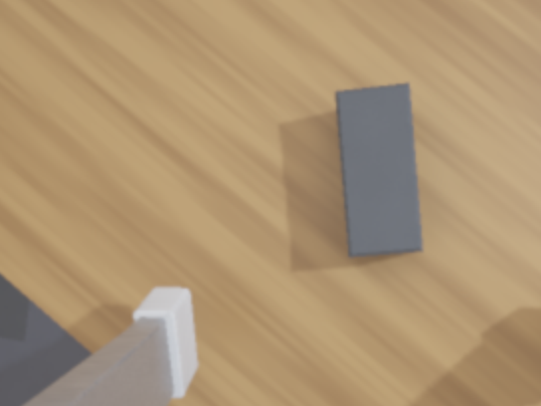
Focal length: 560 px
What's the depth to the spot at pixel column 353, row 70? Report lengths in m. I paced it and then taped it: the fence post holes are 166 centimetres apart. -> The spot at pixel column 353, row 70 sits 0.176 m from the camera.
